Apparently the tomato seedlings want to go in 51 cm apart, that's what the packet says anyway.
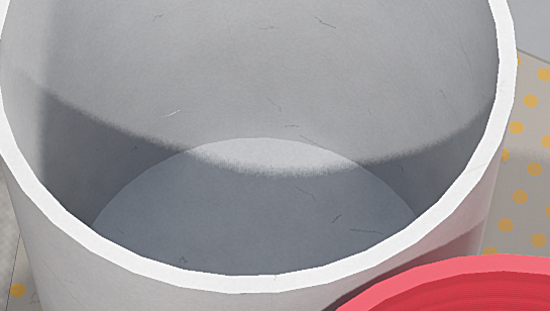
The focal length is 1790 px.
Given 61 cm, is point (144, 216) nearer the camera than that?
Yes
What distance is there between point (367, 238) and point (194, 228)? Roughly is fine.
4 cm
